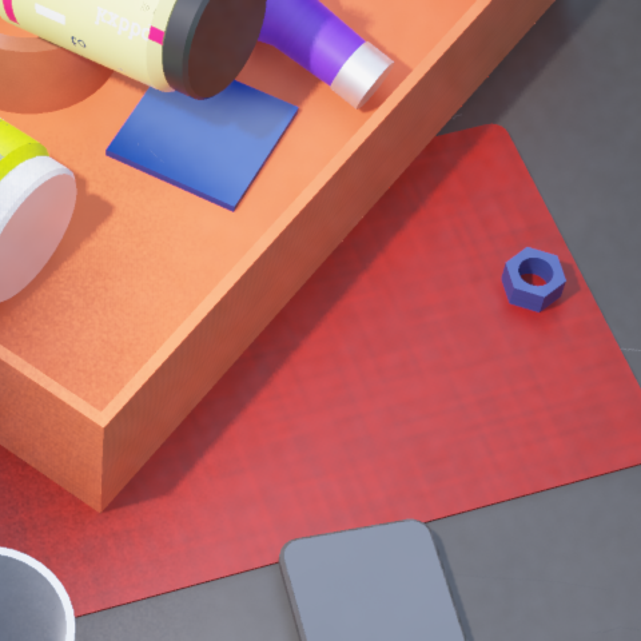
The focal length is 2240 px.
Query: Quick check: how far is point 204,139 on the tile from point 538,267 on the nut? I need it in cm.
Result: My estimate is 17.6 cm.
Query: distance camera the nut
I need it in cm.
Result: Depth: 107.9 cm.
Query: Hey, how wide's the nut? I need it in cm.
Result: Just about 2.9 cm.
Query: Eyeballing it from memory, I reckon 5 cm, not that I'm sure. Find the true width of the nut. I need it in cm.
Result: Around 2.9 cm across.
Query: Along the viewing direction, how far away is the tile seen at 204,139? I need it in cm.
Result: Roughly 111.8 cm.
